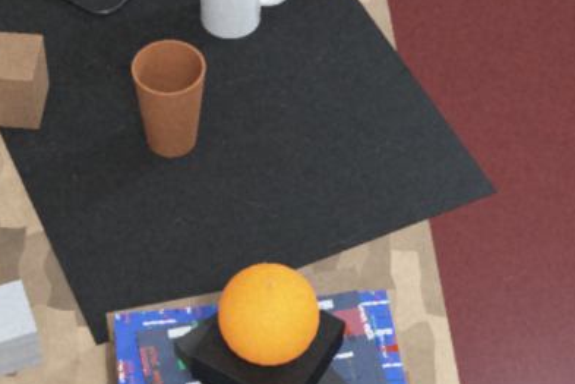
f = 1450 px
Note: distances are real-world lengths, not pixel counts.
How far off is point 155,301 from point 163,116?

0.6 feet.

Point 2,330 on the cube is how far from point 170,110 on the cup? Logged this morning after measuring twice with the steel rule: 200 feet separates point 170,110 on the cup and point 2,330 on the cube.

About 0.9 feet, going by the photo. Is 200 feet a typo?

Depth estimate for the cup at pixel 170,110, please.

4.6 feet.

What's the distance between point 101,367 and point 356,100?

1.3 feet.

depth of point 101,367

4.4 feet.

